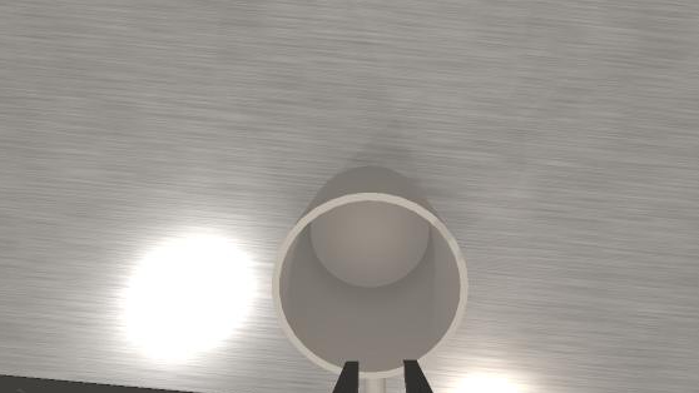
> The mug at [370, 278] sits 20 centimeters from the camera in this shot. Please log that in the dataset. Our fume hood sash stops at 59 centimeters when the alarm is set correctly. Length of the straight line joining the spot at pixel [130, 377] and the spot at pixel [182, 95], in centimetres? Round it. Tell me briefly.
Straight line: 13 centimeters.
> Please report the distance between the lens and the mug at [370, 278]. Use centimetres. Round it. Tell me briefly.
20 centimeters.
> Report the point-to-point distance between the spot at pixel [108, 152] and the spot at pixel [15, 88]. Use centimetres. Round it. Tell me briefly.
I get 4 centimeters.
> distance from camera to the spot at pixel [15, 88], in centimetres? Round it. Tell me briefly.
The depth is 20 centimeters.
